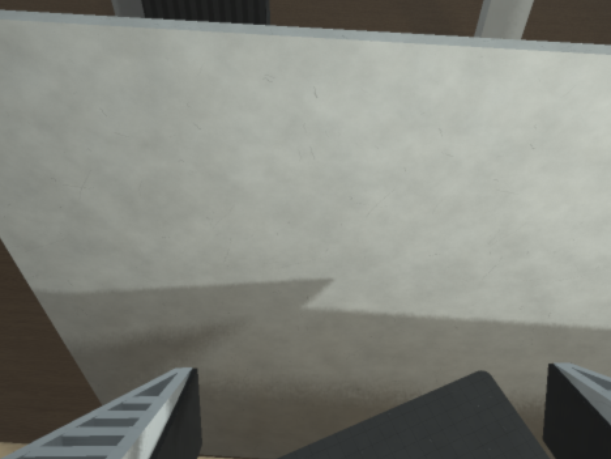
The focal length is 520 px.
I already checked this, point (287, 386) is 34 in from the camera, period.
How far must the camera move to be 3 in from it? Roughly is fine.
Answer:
31 in.
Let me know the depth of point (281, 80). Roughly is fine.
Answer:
About 17 in.
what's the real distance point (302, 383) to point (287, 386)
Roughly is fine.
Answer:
About 1 in.
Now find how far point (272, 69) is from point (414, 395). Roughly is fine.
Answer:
About 24 in.
